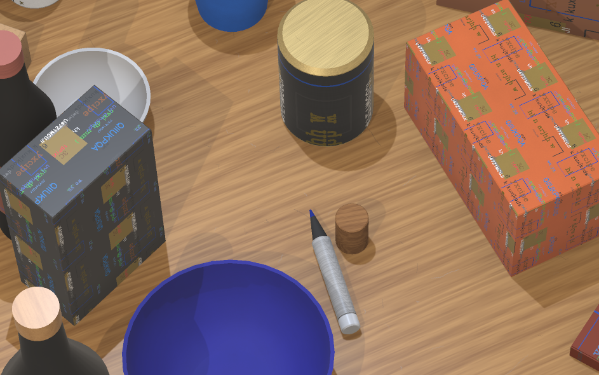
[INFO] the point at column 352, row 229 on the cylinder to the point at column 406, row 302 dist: 0.07 m
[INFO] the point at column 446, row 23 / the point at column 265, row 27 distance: 0.15 m
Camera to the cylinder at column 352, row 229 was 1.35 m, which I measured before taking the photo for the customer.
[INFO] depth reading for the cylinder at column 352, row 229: 1.35 m
